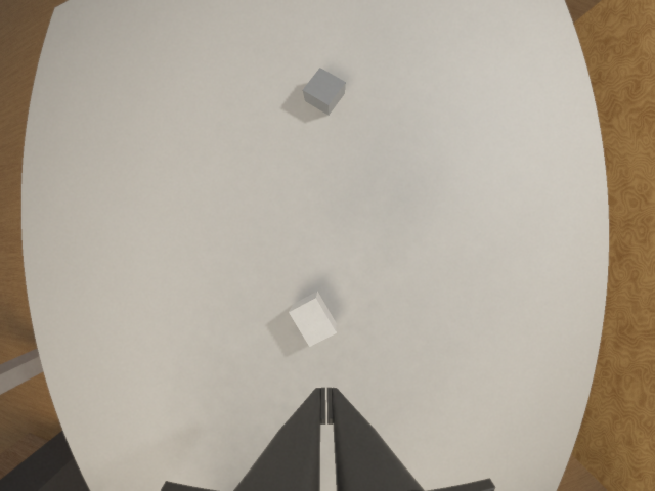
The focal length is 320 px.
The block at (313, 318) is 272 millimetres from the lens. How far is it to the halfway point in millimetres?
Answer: 136 millimetres
